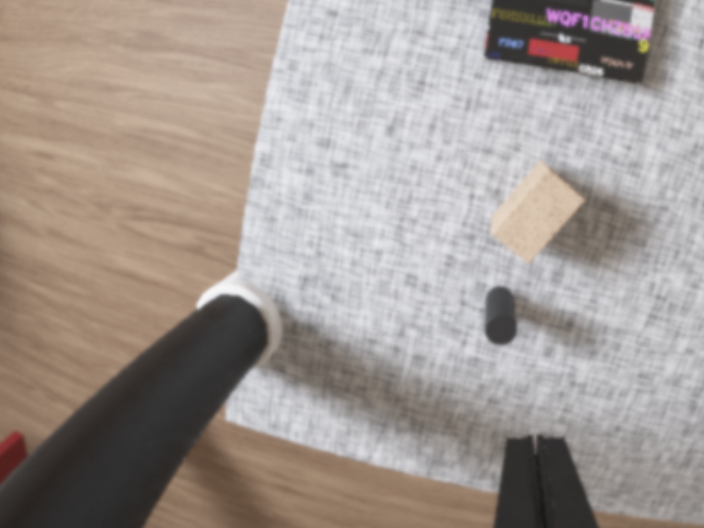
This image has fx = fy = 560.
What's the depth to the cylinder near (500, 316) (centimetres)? Its depth is about 41.8cm.
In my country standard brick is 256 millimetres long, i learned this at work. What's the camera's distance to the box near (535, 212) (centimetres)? Roughly 39.4cm.
